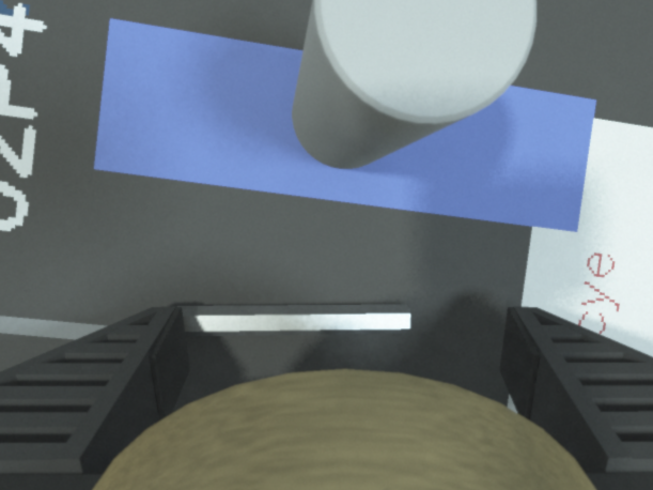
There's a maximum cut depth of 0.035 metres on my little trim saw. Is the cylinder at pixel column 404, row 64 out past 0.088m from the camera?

no

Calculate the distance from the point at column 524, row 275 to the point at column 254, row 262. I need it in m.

0.063m

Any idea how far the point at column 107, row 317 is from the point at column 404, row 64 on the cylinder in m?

0.092m

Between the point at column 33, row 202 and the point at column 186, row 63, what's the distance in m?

0.043m

